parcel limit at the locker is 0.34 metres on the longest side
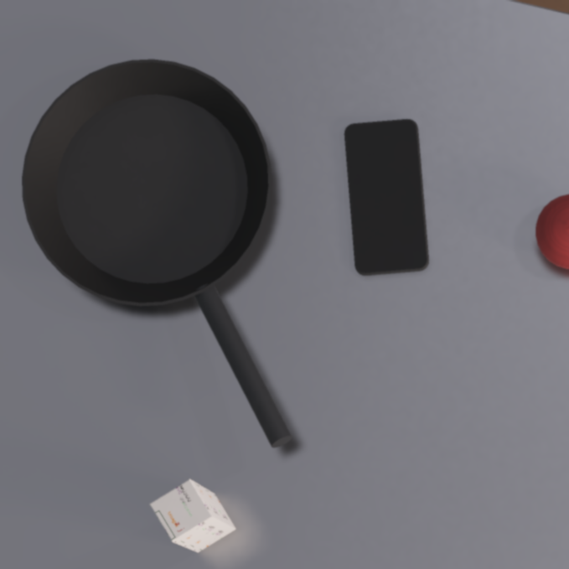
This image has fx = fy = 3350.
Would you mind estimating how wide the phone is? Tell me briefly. Roughly 0.07 metres.
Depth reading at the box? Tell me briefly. Roughly 3.02 metres.
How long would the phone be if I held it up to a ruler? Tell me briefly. Maybe 0.15 metres.
